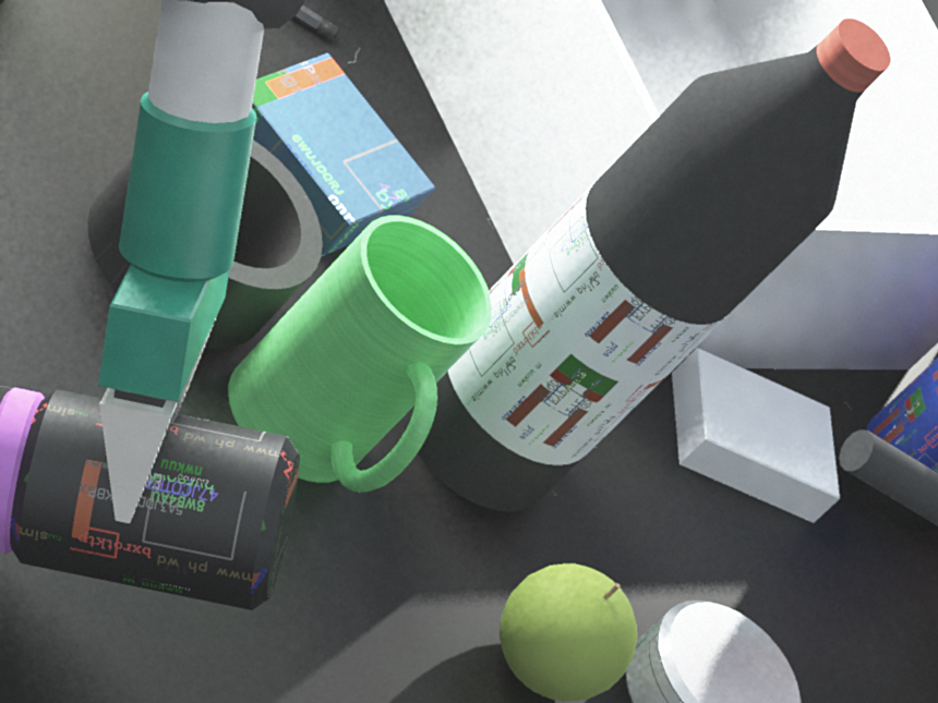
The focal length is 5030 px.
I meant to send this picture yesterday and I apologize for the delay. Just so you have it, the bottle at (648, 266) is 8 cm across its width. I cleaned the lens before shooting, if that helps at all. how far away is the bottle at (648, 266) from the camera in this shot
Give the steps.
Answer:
True span = 8.0 cm (as stated)
Endpoints: (589, 187), (722, 320)
Apparent span = sqrt((722 - 589)^2 + (320 - 187)^2) = 188 px
Depth = focal length * true span / apparent span = 5030 * 8.0 / 188 = 214.0 cm
